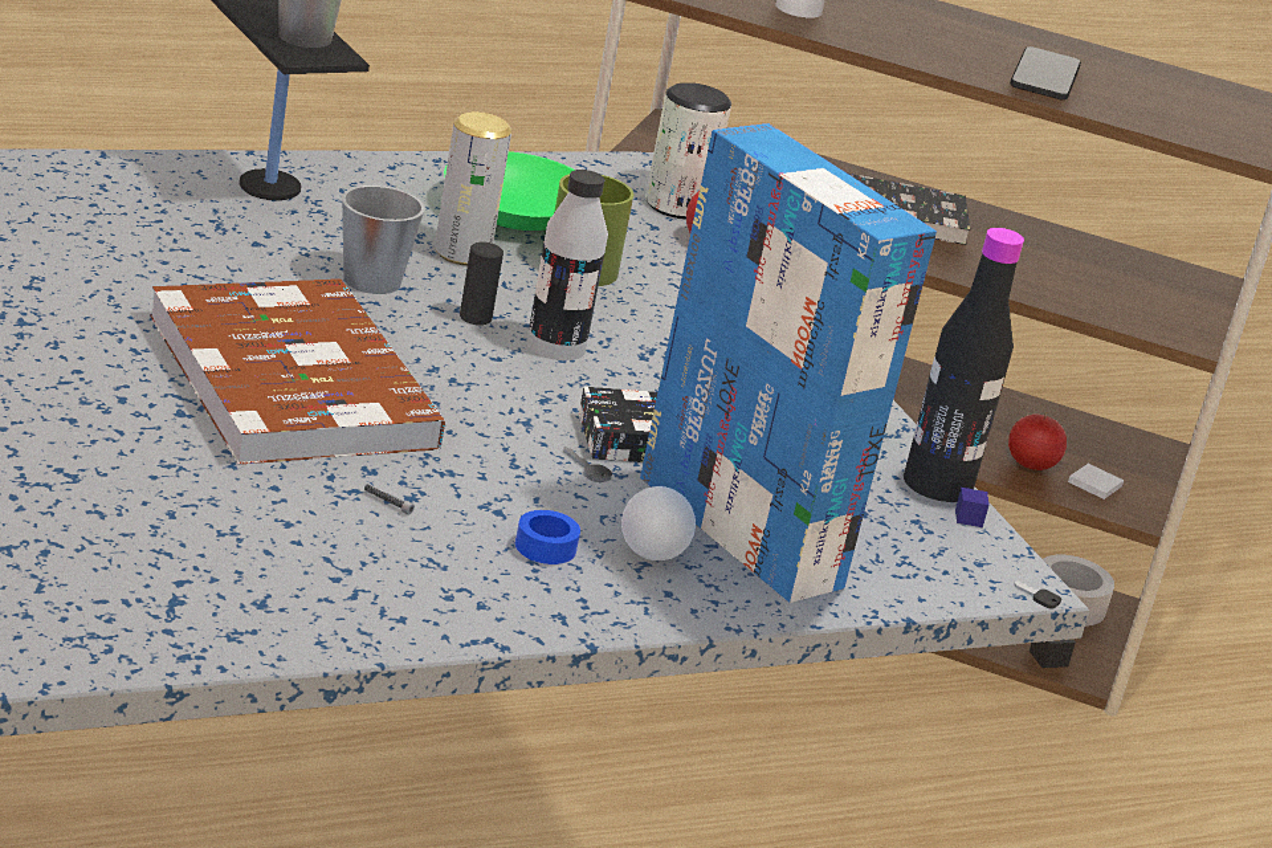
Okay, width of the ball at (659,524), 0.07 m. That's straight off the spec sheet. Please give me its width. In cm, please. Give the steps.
Actual size: about 7.0 cm (as stated)
There's nothing to calculate: the width is 7.0 cm.
